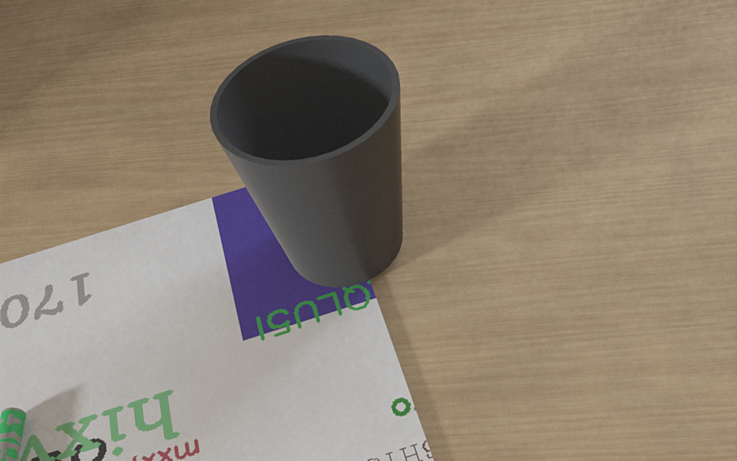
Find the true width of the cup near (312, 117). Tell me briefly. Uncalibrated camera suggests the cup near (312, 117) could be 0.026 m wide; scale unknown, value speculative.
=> Somewhere near 0.072 m.
